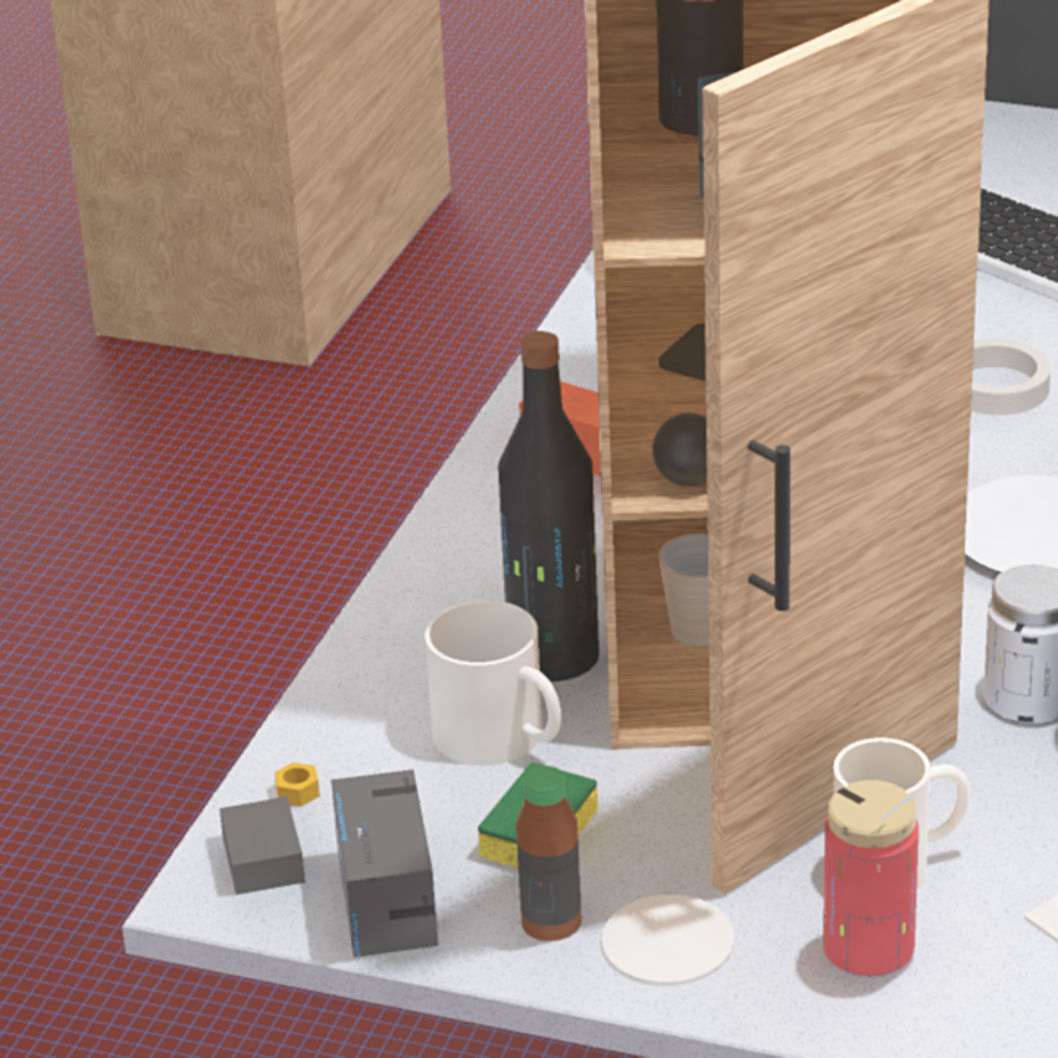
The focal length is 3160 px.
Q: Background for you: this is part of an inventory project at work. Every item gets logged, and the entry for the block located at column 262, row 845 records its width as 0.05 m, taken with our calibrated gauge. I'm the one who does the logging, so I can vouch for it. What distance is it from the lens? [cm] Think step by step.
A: Physical size = 5.0 cm, as given
Opposite edges: (226, 851), (297, 838)
Apparent size = sqrt((297 - 226)^2 + (851 - 838)^2) = 72 px
Depth = focal length * physical size / apparent size = 3160 * 5.0 / 72 = 219.4 cm
